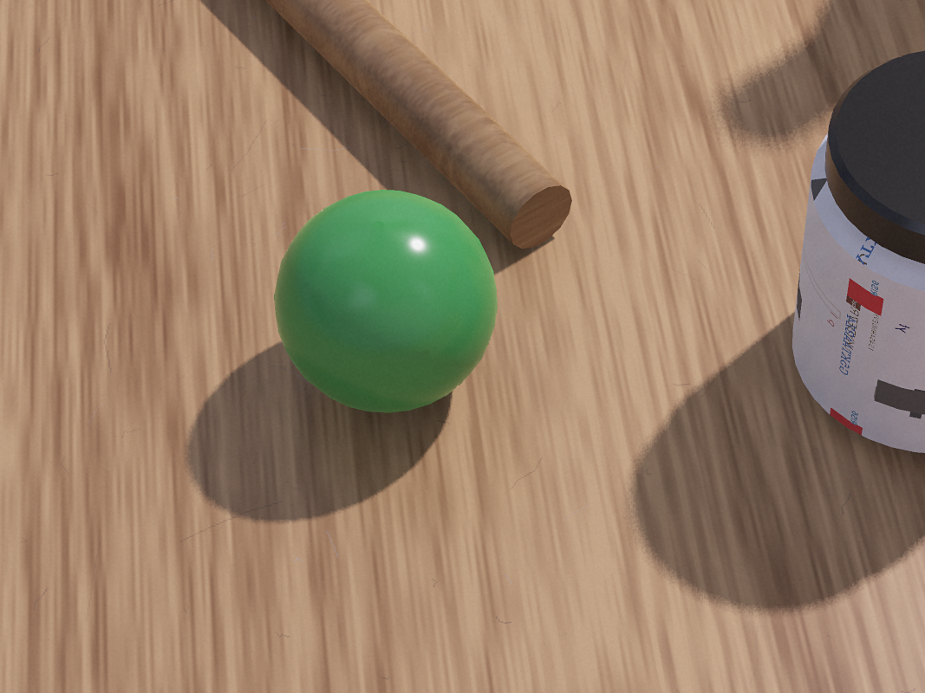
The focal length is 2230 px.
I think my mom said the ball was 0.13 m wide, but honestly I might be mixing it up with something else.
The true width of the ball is 0.065 m.
